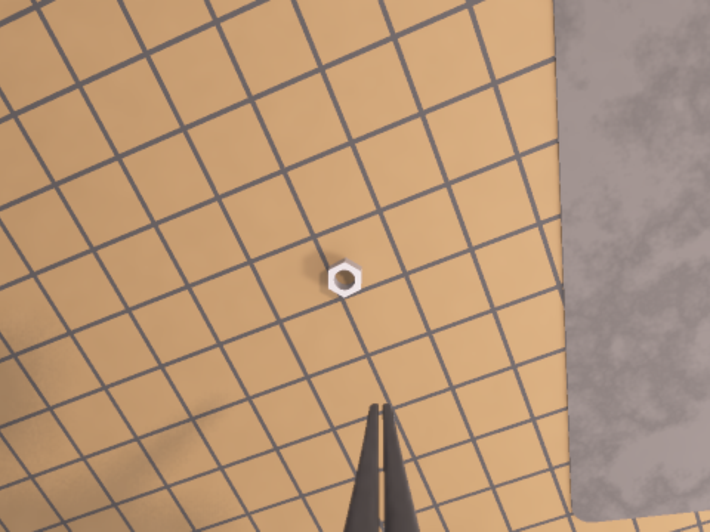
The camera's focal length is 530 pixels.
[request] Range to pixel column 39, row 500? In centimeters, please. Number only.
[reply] 25.9
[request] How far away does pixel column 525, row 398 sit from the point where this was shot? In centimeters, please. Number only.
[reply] 23.1
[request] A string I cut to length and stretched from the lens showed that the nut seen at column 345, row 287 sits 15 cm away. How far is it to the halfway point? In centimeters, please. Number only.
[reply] 7.5
